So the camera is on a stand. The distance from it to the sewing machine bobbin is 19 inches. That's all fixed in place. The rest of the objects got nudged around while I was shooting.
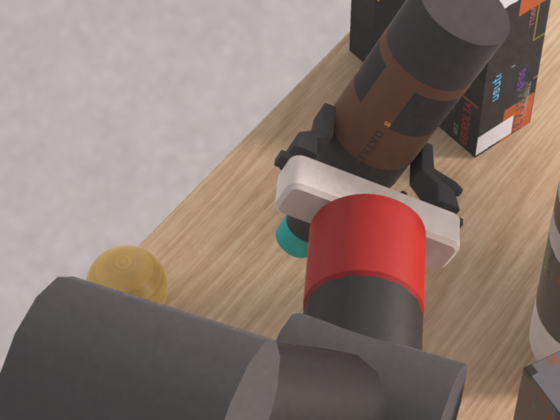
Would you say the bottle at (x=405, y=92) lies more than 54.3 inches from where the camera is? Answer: no
